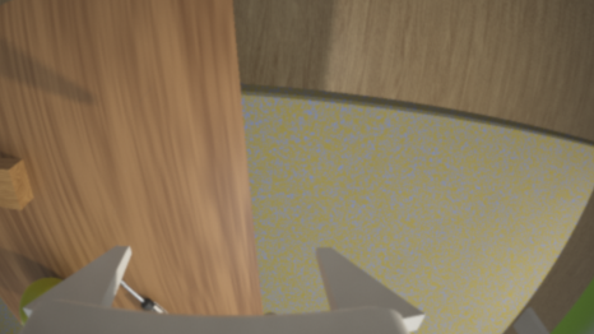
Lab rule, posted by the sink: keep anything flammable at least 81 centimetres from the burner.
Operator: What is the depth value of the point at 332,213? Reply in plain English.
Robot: The distance between the lens and the point at 332,213 is 23.1 centimetres.
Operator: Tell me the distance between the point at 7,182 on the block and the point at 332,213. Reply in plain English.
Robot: The vector from the point at 7,182 on the block to the point at 332,213 has a length of 25.4 centimetres.
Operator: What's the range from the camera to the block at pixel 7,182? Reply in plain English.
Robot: Seen from the camera, the block at pixel 7,182 lies at a depth of 15.9 centimetres.
